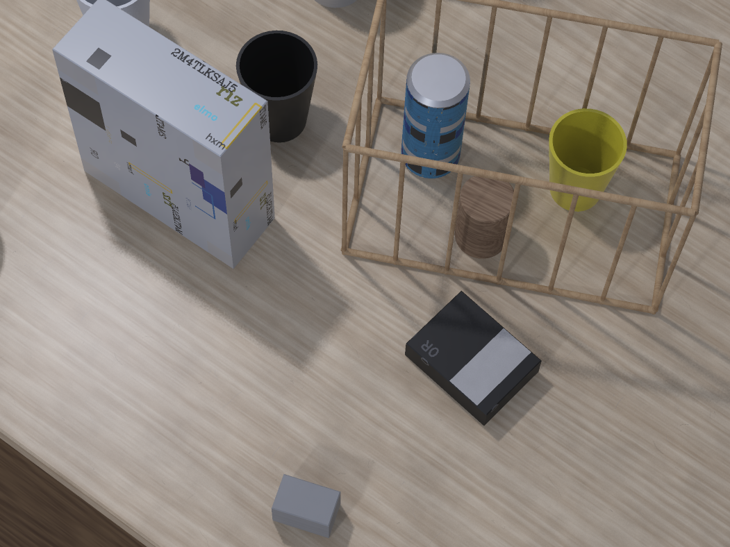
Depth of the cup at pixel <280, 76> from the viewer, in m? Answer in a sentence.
The cup at pixel <280, 76> sits about 1.6 m away.

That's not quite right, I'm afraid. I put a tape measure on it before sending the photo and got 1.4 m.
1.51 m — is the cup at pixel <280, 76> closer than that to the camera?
yes

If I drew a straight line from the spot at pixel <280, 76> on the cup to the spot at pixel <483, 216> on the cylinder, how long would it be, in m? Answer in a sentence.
I get 0.21 m.

